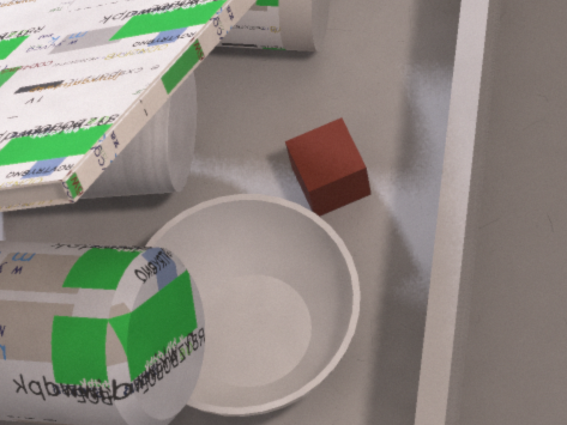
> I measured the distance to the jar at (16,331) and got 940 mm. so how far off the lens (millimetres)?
940 mm.
